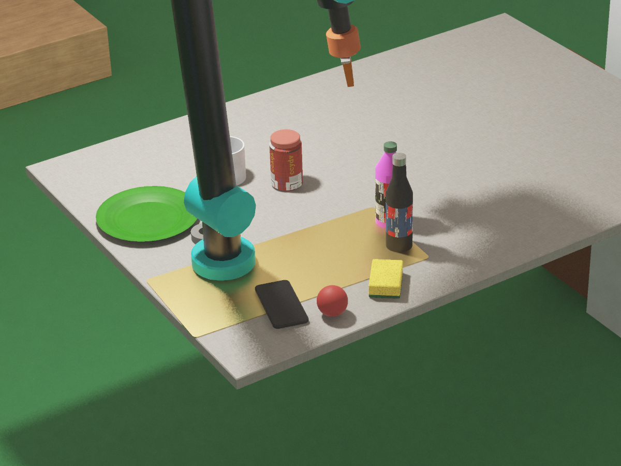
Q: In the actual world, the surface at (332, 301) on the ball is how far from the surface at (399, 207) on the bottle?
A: 0.3 m
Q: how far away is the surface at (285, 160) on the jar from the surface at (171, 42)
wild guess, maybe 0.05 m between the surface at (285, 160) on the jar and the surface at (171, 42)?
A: 2.83 m
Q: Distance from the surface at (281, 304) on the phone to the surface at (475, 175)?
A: 0.7 m
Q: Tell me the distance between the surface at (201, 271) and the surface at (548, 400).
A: 1.44 m
